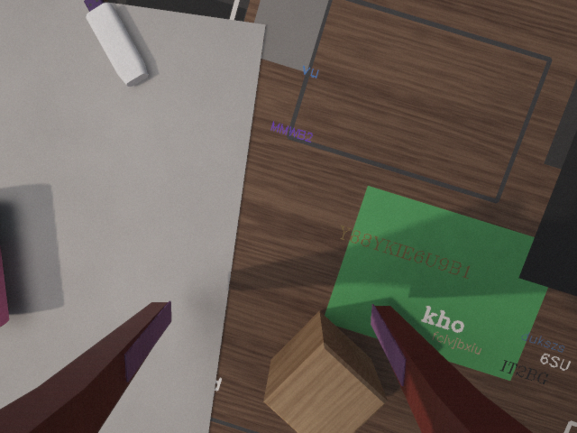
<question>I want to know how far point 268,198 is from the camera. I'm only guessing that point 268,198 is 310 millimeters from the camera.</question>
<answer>I'd estimate 163 millimeters.</answer>
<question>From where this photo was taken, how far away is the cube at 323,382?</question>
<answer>Estimated at 133 millimeters.</answer>
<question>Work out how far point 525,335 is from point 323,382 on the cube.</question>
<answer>~108 millimeters</answer>
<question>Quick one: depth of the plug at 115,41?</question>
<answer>Its depth is about 152 millimeters.</answer>
